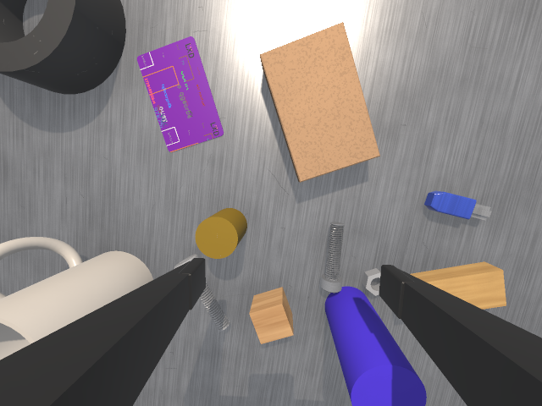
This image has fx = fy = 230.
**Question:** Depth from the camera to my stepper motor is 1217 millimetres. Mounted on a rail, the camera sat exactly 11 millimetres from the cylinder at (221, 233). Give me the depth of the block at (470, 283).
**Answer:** 192 millimetres

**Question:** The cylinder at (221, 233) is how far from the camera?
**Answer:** It looks closer to 173 millimetres, so I'd double-check that 11 millimetres.

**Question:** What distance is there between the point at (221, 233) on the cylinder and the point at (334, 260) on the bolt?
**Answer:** 99 millimetres

